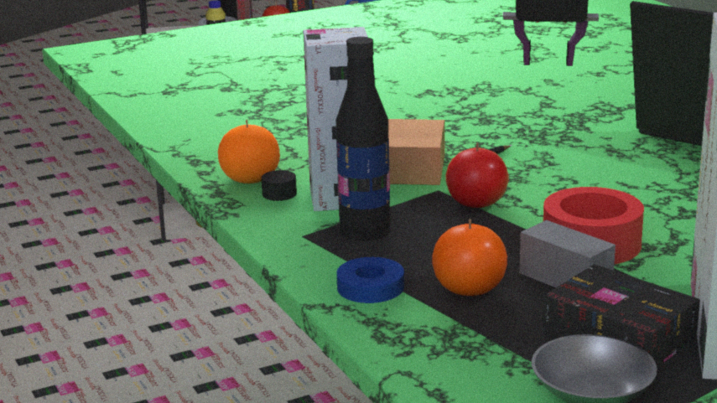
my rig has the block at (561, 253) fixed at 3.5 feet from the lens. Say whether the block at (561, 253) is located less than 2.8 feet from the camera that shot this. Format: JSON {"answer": false}
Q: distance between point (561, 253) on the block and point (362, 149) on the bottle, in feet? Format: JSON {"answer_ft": 0.7}
